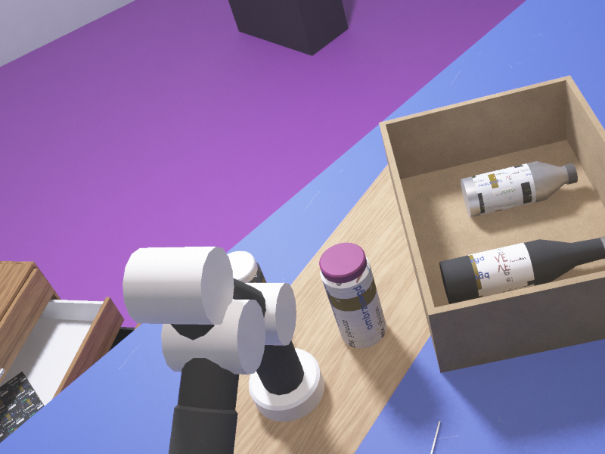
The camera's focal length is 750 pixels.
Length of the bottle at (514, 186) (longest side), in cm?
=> 17 cm
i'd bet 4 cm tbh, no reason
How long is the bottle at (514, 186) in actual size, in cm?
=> 17 cm
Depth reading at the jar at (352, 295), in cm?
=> 95.2 cm
